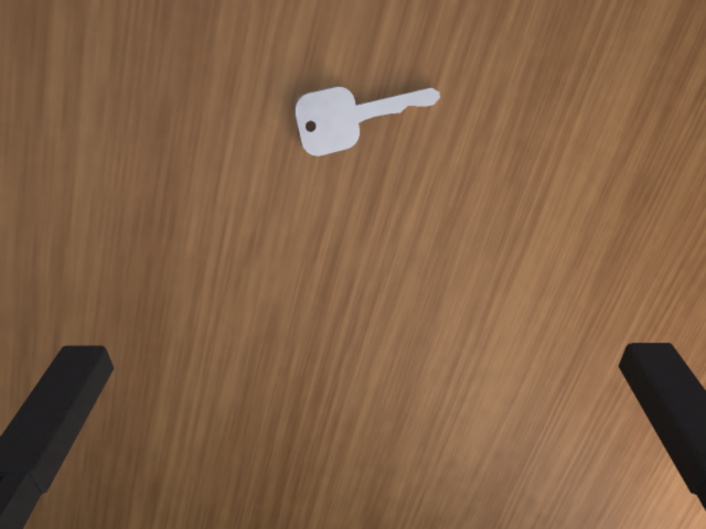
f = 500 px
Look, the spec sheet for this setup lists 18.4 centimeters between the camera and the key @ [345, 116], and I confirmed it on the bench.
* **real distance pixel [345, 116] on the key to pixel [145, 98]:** 6.8 centimeters.
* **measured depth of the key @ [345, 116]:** 18.4 centimeters.
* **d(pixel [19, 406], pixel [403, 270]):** 16.1 centimeters.
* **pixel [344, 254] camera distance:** 21 centimeters.
